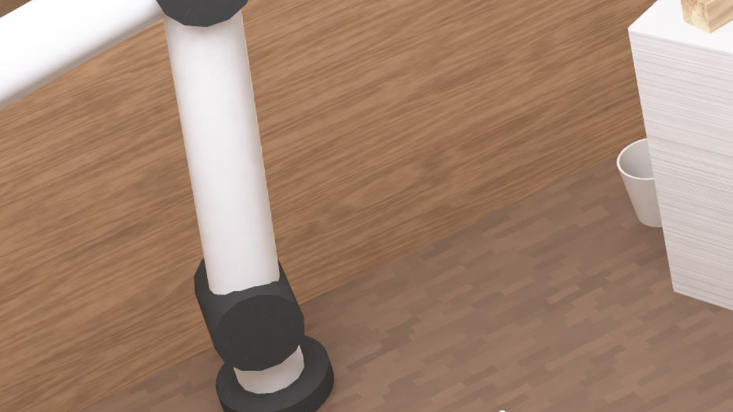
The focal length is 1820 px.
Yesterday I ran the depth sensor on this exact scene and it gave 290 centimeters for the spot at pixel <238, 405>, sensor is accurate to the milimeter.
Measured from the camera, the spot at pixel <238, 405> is 290 centimeters away.
